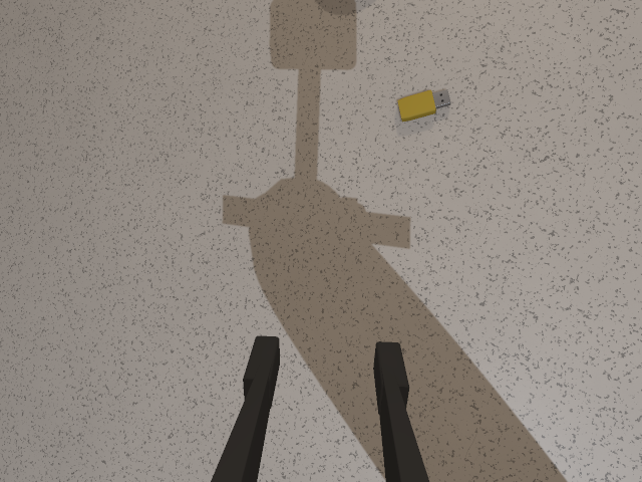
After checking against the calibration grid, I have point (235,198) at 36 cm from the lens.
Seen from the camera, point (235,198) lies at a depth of 36 cm.
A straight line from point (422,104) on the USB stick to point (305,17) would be 14 cm long.
